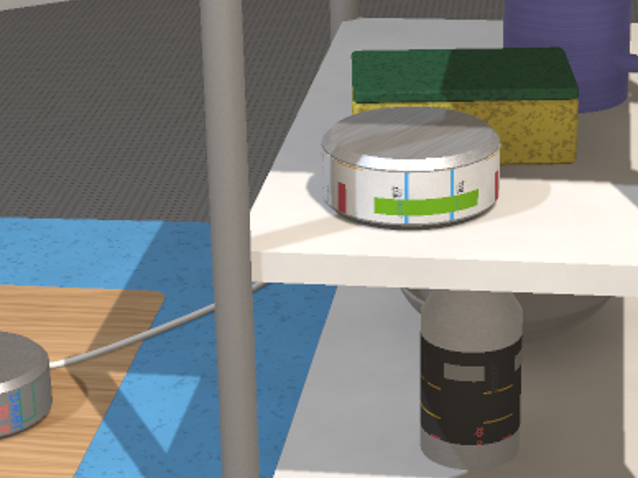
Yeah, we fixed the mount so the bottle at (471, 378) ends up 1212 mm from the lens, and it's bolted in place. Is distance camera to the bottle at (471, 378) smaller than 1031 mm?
no

